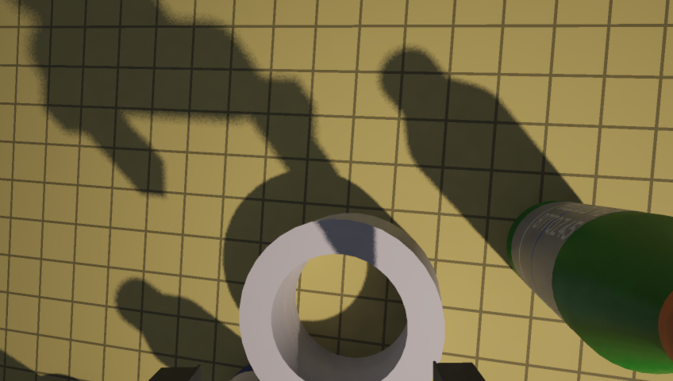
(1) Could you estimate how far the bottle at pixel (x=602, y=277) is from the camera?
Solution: approx. 141 millimetres
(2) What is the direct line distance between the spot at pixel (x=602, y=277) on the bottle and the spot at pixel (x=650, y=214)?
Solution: approx. 30 millimetres
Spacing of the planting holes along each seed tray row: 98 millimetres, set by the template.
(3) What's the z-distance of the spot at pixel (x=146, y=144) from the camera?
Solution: approx. 310 millimetres
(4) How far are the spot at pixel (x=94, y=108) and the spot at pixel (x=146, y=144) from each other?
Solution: approx. 50 millimetres
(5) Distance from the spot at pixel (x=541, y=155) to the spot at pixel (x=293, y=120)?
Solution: approx. 156 millimetres
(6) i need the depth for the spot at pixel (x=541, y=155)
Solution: approx. 259 millimetres
